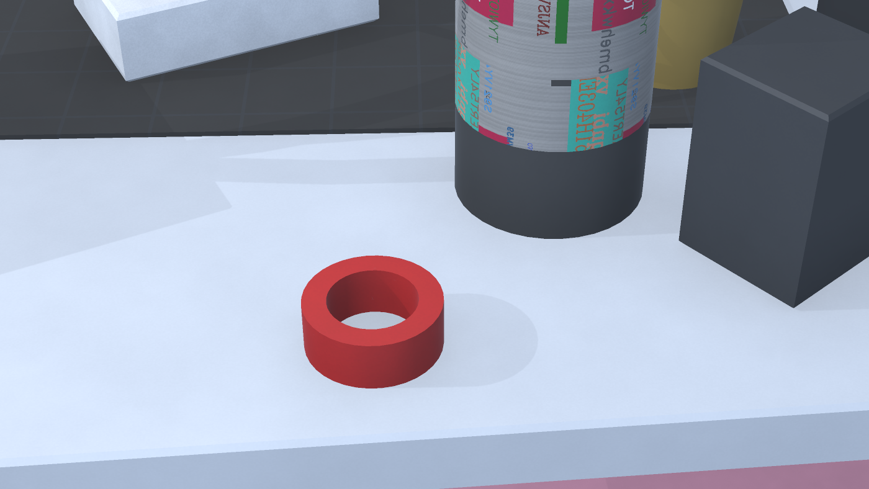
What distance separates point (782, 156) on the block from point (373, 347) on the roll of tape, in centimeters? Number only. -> 15.4
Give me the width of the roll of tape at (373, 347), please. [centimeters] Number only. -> 4.8
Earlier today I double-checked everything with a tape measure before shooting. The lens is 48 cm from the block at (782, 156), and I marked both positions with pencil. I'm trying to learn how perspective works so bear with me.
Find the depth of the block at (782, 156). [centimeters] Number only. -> 48
